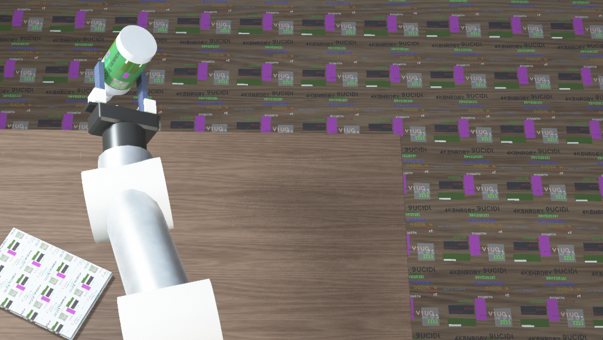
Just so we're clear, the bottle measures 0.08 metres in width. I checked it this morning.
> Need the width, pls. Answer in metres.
0.08
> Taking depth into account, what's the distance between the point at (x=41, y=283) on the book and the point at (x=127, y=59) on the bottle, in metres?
0.66
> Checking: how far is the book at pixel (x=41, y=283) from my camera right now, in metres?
2.53
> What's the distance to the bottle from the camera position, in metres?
2.15
